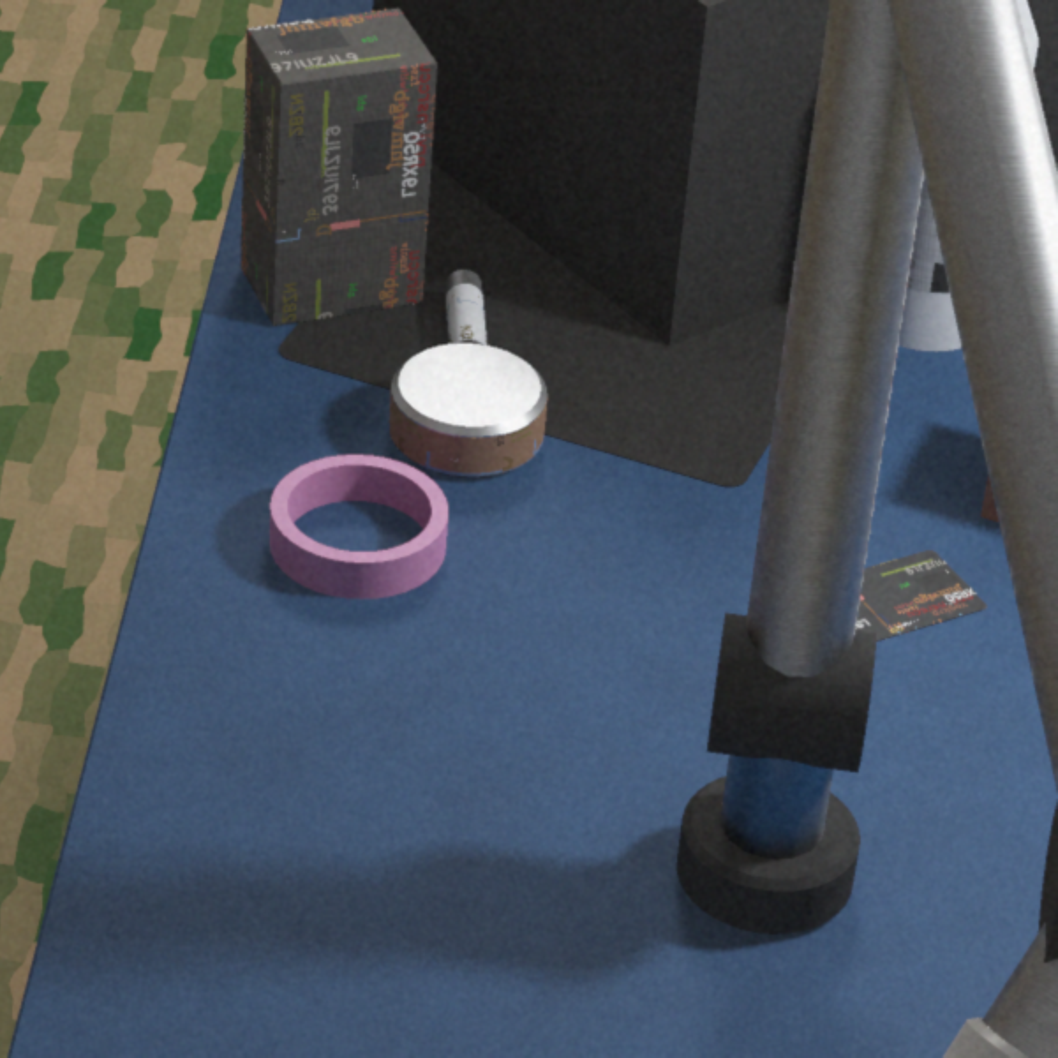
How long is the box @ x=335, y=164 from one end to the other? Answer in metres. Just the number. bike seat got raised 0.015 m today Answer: 0.17
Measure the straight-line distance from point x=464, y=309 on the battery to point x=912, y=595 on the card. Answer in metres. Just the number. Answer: 0.32
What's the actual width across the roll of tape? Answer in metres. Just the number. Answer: 0.09
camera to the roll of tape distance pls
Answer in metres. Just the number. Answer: 1.87
